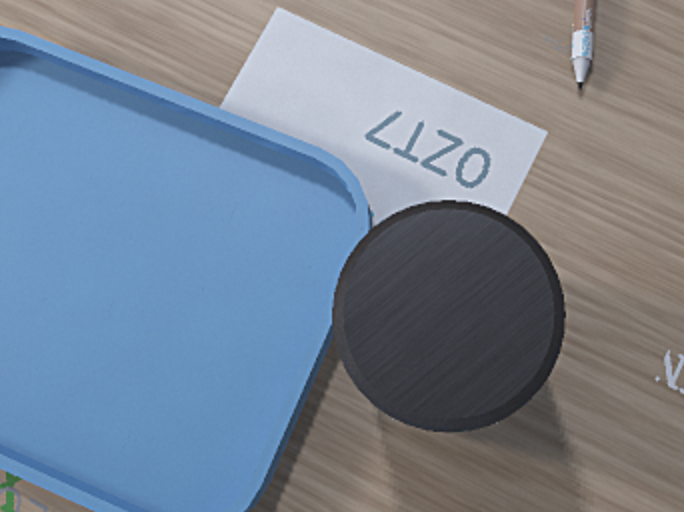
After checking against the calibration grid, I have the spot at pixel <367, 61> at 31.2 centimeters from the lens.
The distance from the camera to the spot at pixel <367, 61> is 31.2 centimeters.
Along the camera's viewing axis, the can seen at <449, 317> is 20.5 centimeters out.
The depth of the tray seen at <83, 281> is 30.6 centimeters.
